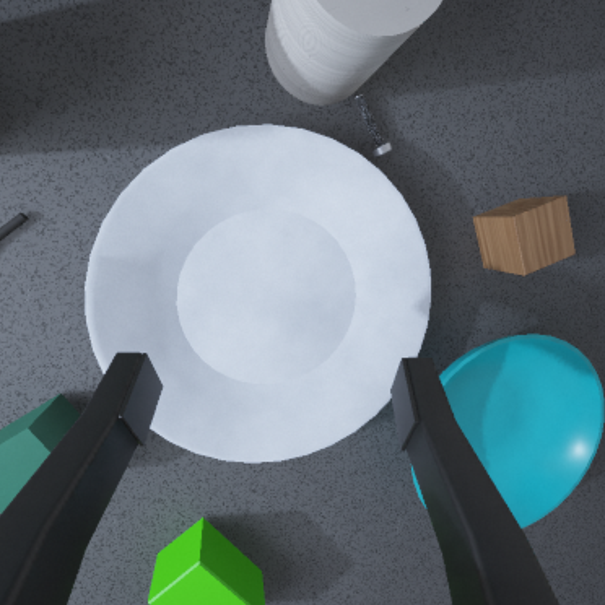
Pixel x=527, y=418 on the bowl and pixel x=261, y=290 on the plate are 9.4 inches apart.
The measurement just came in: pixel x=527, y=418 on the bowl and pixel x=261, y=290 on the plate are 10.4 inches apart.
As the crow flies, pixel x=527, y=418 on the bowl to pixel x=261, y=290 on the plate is 10.4 inches.
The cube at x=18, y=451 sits 8.2 inches from the camera.
